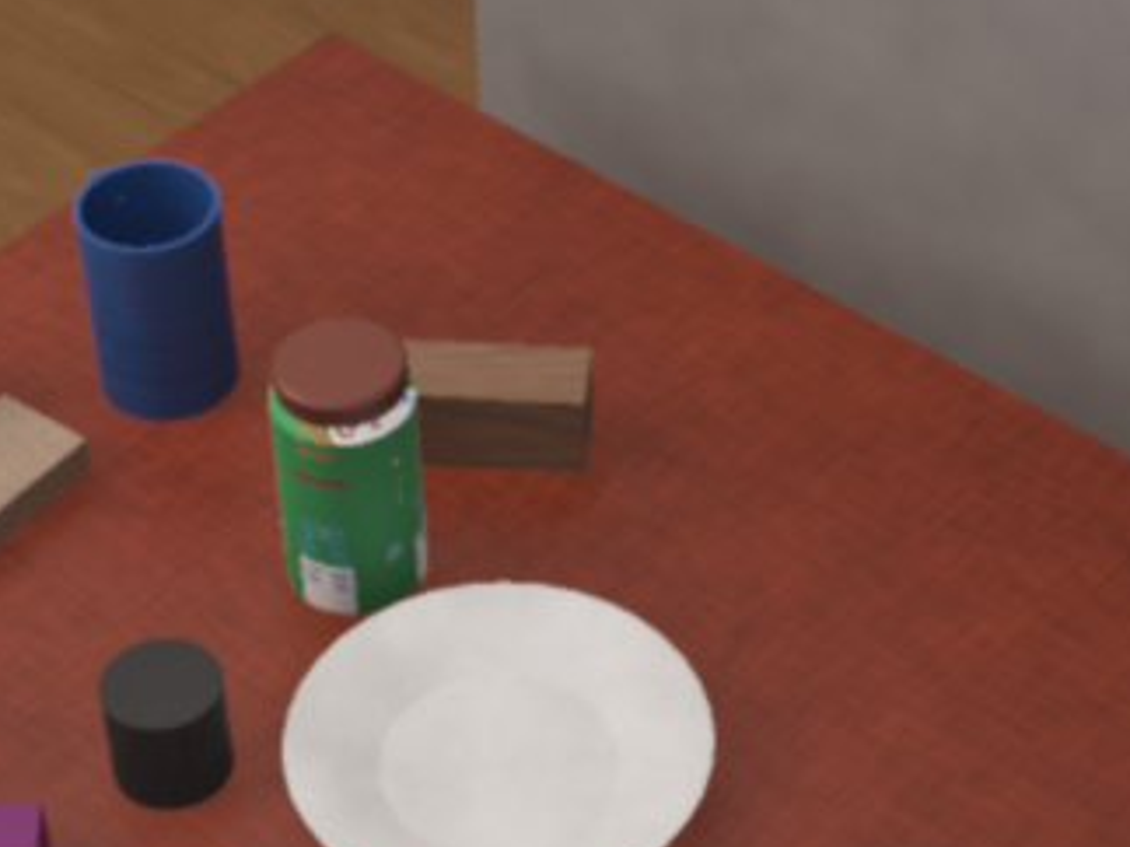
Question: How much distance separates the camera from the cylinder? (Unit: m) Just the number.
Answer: 1.3

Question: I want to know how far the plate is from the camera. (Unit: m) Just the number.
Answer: 1.35

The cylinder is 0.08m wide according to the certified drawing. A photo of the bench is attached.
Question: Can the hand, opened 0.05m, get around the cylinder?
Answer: No.

